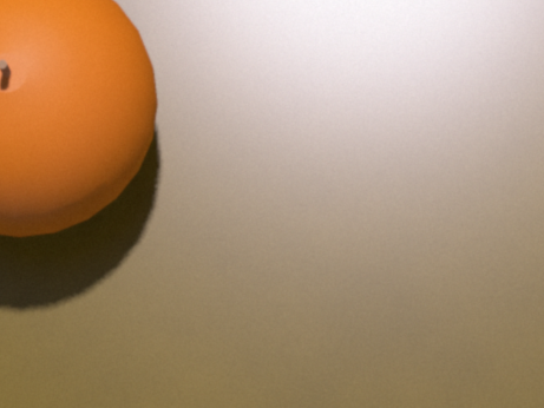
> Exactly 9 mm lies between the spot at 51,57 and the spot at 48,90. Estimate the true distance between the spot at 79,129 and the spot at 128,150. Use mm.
19 mm
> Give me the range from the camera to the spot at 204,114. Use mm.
930 mm
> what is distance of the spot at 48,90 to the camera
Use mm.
863 mm
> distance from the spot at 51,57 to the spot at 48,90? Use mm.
9 mm
